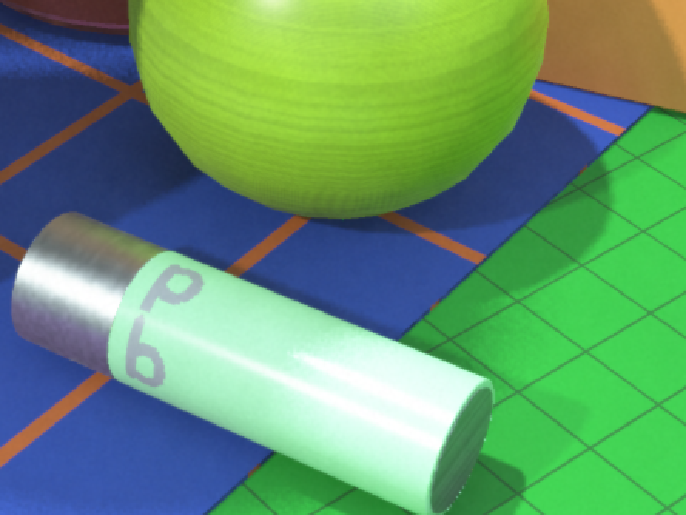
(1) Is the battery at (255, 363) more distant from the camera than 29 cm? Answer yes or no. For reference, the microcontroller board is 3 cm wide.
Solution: No.
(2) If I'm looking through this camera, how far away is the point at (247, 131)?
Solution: Approximately 27 cm.
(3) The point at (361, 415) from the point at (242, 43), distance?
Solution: Approximately 6 cm.
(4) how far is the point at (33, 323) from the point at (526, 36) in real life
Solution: Approximately 9 cm.
